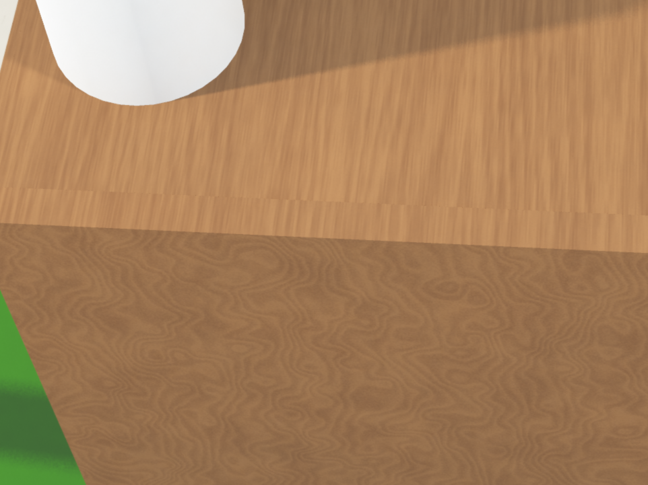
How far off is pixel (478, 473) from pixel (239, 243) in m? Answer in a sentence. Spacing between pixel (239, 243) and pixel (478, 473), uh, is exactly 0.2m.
Between pixel (239, 243) and pixel (478, 473), the distance is 0.2m.
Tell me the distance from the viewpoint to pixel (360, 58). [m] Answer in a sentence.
Pixel (360, 58) has a depth from the camera of 0.699m.
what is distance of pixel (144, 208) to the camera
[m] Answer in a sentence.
Pixel (144, 208) is at a depth of 0.668m.
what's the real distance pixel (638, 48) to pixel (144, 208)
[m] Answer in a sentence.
The distance from pixel (638, 48) to pixel (144, 208) is 0.196m.
